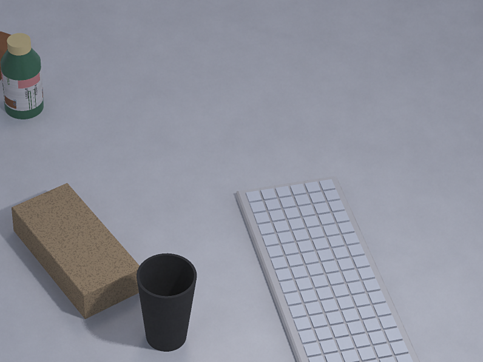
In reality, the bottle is 0.05 meters wide.
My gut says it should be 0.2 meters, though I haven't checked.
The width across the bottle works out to 0.05 meters.
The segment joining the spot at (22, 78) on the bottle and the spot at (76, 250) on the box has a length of 0.29 meters.
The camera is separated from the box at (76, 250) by 1.63 meters.
